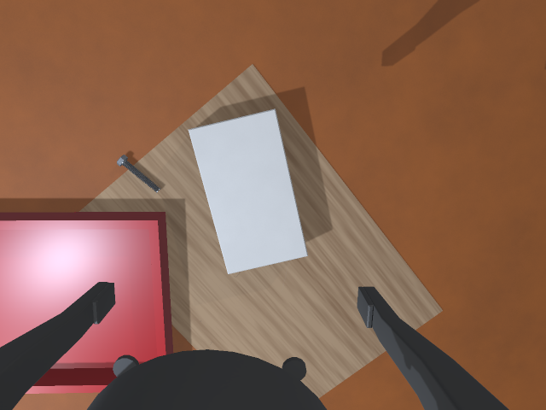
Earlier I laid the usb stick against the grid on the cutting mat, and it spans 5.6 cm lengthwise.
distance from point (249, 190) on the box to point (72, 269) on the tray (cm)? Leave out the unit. 18.5
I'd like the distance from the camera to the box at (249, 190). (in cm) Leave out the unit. 32.9
